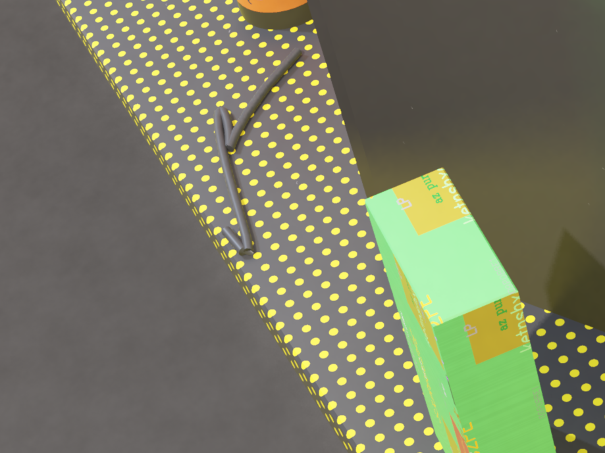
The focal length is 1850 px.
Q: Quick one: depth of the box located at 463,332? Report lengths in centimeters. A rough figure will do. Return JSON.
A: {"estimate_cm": 78}
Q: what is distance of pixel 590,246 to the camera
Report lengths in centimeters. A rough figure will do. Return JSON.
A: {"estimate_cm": 93}
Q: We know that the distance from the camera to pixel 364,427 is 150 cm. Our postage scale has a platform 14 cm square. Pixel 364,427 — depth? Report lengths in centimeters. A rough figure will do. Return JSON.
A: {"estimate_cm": 150}
